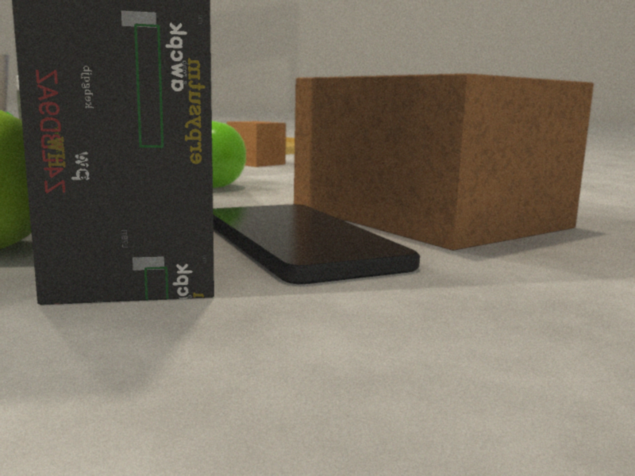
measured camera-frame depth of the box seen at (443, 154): 12.1 inches.
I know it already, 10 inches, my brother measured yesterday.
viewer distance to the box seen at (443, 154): 10 inches.
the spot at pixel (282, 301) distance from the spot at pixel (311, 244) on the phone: 2 inches.
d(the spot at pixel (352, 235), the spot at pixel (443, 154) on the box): 2.1 inches.
